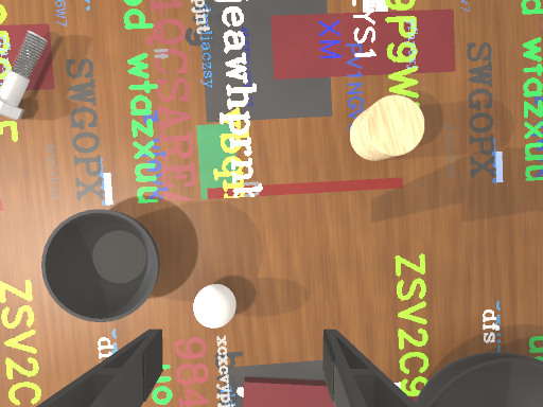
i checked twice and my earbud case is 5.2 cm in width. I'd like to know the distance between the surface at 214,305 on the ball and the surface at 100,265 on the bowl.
~12.1 cm.

